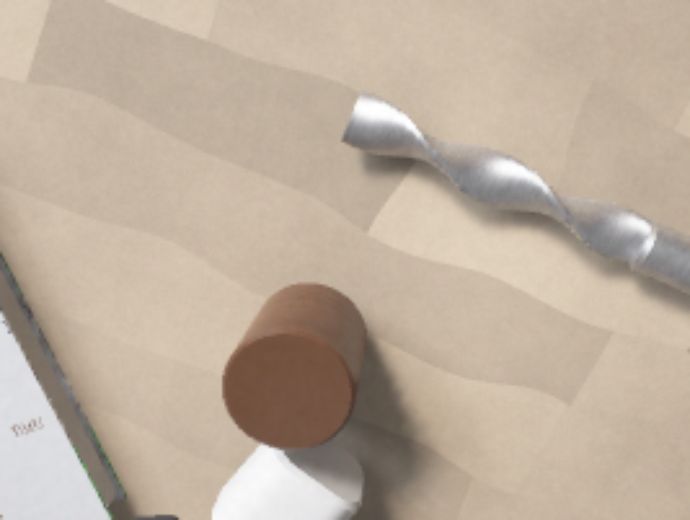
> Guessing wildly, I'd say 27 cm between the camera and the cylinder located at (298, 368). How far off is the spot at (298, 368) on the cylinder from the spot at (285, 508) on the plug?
4.1 cm
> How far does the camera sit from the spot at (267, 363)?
16.8 cm
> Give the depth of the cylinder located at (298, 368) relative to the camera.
16.7 cm
